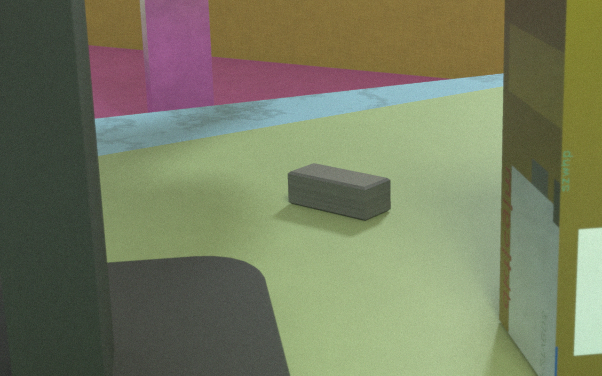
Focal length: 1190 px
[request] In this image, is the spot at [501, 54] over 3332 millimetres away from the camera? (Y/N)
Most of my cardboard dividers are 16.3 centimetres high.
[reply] Y
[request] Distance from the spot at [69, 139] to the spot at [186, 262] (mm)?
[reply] 157
